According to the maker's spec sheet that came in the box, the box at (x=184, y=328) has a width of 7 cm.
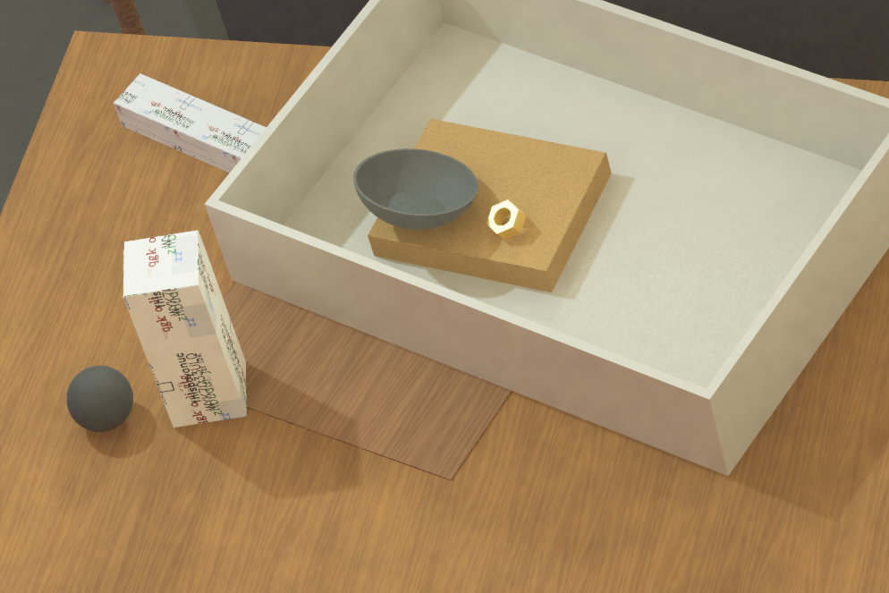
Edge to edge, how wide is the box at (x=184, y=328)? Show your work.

Actual size = 7.0 cm (given)
Answer: 7.0 cm
